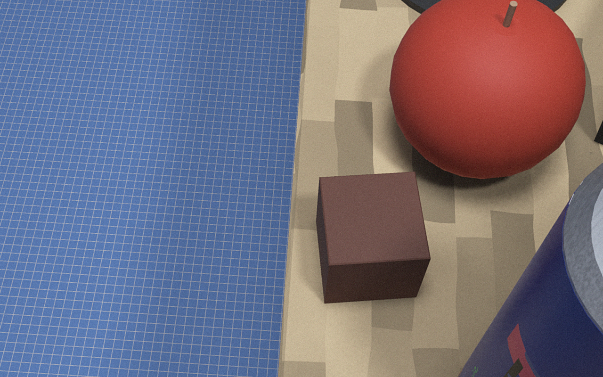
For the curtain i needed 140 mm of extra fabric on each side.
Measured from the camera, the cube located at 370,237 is 262 mm away.
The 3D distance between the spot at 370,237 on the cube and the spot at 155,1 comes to 1310 mm.
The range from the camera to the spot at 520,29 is 267 mm.
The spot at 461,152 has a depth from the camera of 277 mm.
